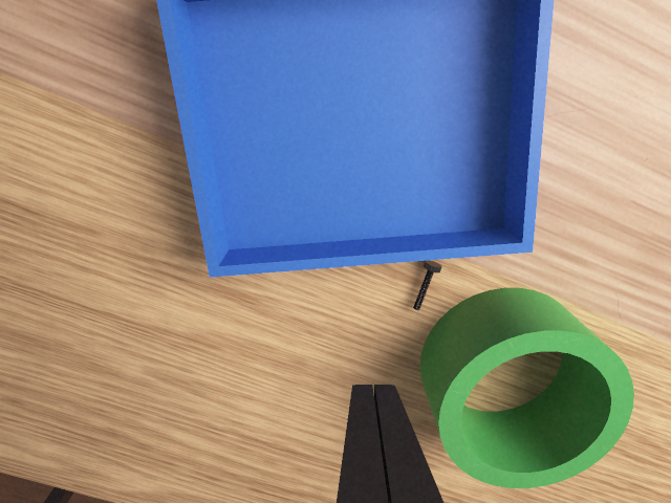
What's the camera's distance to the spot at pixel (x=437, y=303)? 25.2 centimetres
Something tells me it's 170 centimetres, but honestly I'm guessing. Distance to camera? 25.2 centimetres
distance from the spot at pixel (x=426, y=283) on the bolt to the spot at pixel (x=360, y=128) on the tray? 9.1 centimetres
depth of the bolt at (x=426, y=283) 24.1 centimetres
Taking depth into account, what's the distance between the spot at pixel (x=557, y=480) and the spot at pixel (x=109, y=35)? 32 centimetres
